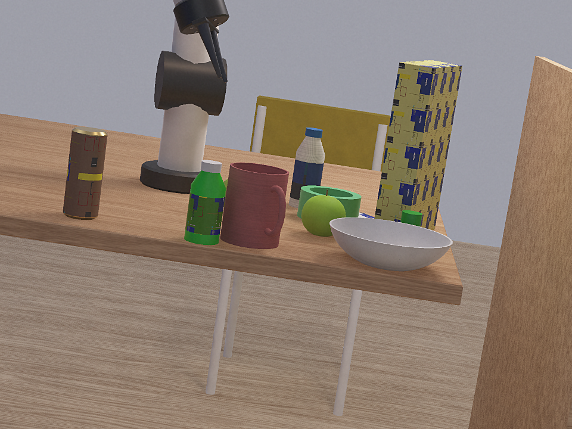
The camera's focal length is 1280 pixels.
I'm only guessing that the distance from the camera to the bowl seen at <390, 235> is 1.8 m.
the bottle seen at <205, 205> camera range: 1.87 m
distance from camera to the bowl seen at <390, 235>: 2 m
